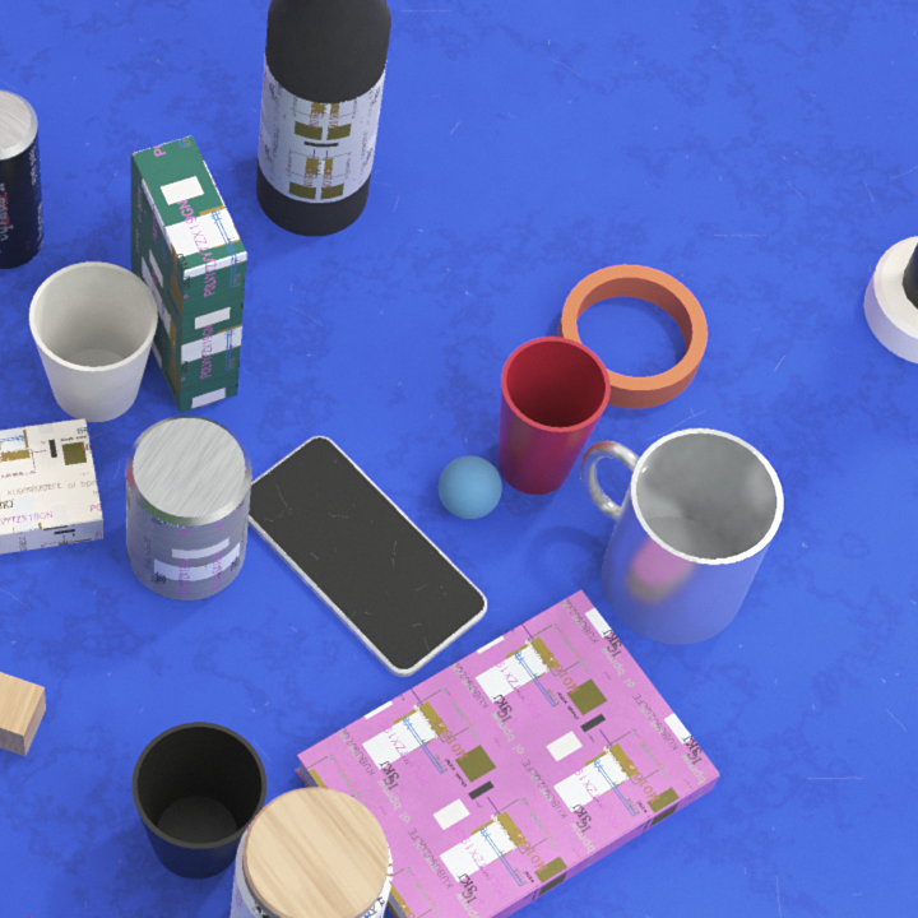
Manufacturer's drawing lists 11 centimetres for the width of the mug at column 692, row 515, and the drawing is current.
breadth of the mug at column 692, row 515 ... 11 centimetres
